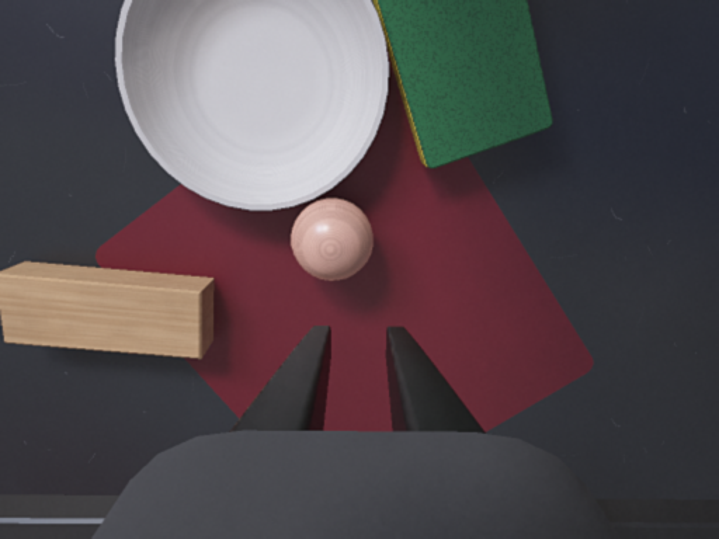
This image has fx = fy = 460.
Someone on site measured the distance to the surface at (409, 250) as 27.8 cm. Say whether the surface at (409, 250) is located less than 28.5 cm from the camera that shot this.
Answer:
Yes
